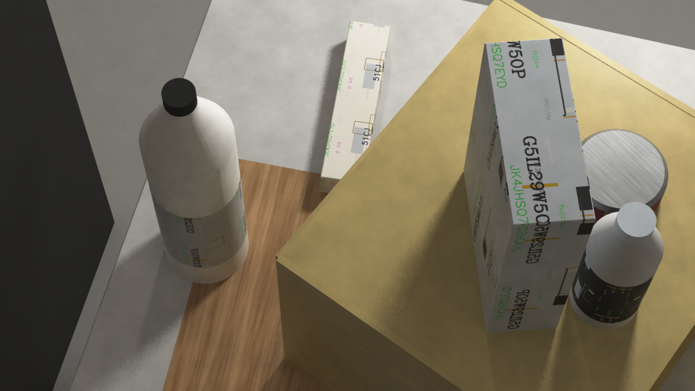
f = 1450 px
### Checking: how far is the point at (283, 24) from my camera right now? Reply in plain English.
The distance between the lens and the point at (283, 24) is 166.3 centimeters.

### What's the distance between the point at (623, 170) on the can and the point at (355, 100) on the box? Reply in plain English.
The vector from the point at (623, 170) on the can to the point at (355, 100) on the box has a length of 40.2 centimeters.

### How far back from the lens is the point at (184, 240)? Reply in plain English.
The point at (184, 240) sits 142.3 centimeters from the camera.

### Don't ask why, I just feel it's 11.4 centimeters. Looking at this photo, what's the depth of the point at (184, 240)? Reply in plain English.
Along the camera's viewing axis, the point at (184, 240) is 142.3 centimeters out.

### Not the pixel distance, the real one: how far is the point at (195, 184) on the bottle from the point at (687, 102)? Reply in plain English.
Measured in 3D, the distance from the point at (195, 184) on the bottle to the point at (687, 102) is 60.7 centimeters.

